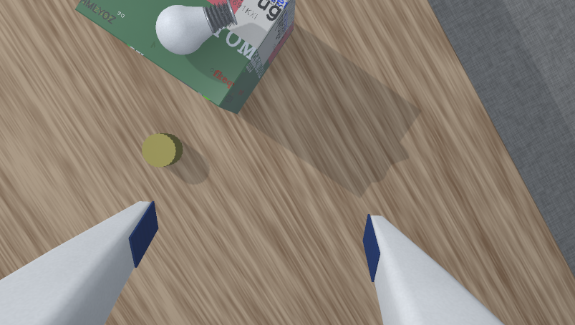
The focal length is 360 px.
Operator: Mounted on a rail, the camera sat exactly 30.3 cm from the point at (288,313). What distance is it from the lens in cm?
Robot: 30.3 cm
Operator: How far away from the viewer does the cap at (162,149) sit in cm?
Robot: approx. 27.2 cm
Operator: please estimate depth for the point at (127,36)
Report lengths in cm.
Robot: approx. 20.6 cm
